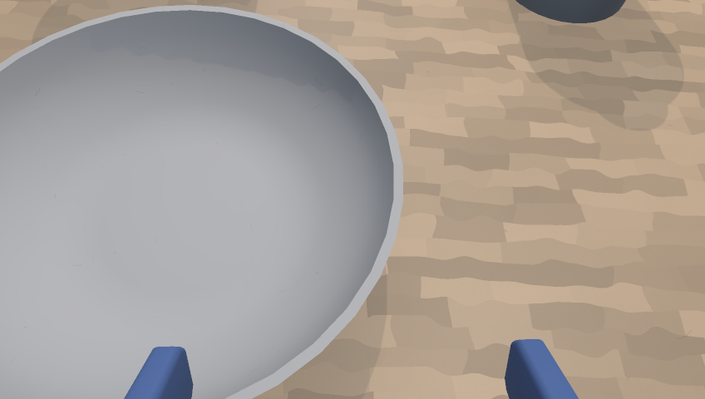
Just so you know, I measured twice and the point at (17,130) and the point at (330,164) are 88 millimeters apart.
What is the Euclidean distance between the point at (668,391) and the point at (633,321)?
approximately 19 millimeters
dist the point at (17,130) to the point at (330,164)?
88 millimeters
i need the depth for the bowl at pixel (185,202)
approximately 141 millimeters
